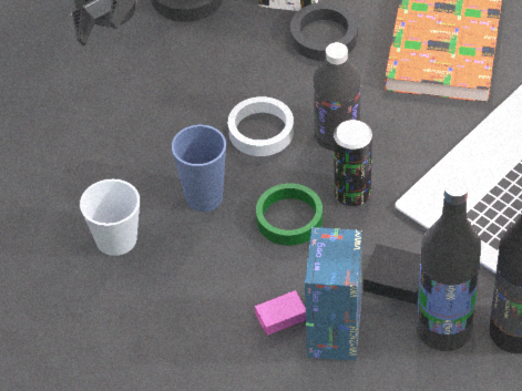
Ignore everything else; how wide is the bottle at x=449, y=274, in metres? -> Around 0.07 m
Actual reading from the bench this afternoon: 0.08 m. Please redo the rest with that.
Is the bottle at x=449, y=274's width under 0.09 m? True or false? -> True
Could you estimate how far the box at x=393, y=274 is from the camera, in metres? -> Around 2.42 m
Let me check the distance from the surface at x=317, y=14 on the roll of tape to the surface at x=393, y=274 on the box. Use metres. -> Around 0.57 m
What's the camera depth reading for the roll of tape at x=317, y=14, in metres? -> Around 2.78 m
